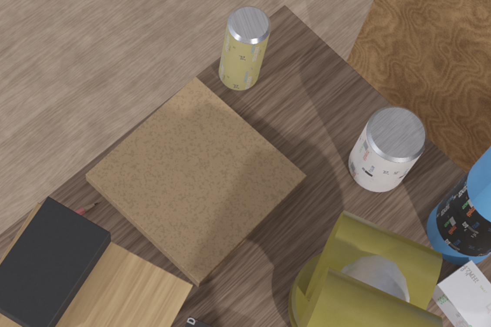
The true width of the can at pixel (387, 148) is 0.072 m.
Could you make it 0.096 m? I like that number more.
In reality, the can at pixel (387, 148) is 0.072 m wide.
